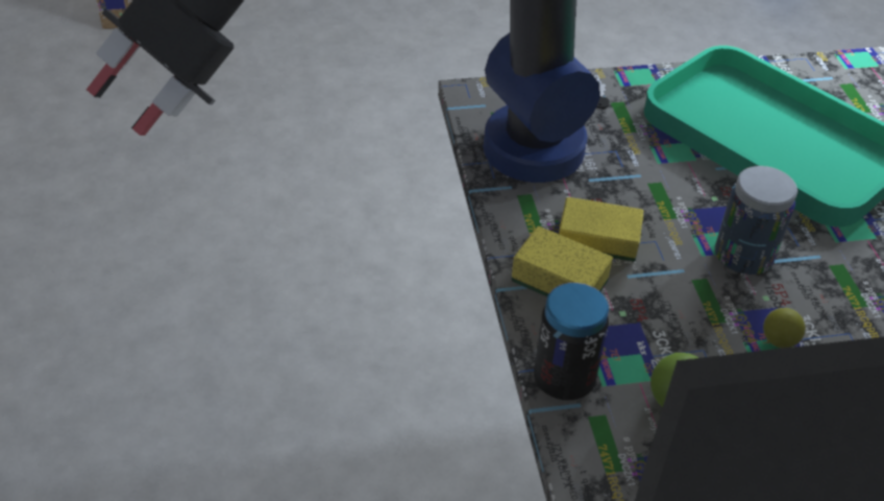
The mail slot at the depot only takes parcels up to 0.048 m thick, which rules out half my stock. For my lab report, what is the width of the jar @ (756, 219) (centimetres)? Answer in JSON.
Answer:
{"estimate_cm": 6.6}
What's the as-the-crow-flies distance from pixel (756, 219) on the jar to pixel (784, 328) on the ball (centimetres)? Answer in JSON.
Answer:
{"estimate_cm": 12.2}
